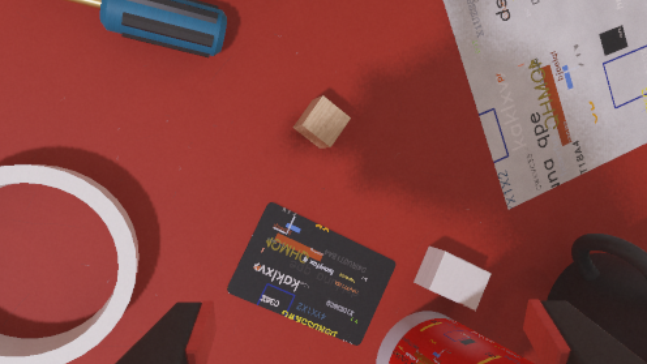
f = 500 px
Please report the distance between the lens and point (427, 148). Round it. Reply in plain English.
It's roughly 30 cm from the lens.

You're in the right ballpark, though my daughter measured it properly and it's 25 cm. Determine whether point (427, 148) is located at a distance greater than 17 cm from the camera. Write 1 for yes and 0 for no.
1

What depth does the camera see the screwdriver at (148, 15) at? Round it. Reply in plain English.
19 cm from the camera.

